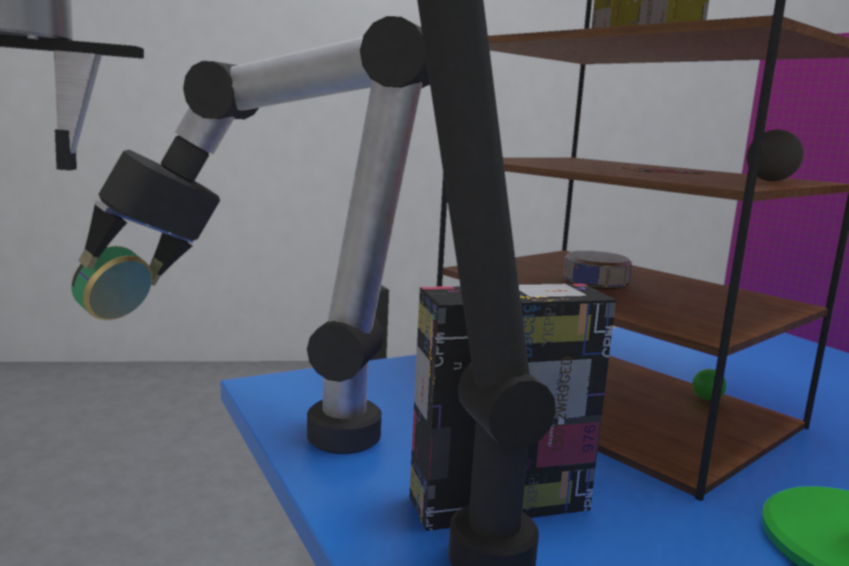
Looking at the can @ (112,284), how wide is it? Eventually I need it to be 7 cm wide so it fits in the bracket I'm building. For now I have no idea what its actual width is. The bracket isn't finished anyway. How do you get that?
Distance from the camera ≈ 77.8 cm
Endpoints: (85, 309), (138, 256)
Size in pixels = √((138 - 85)² + (309 - 256)²) = 75 px
Focal length ≈ 680 px
True size = distance from the camera · size in pixels / focal length = 77.8 · 75 / 680 = 8.6 cm
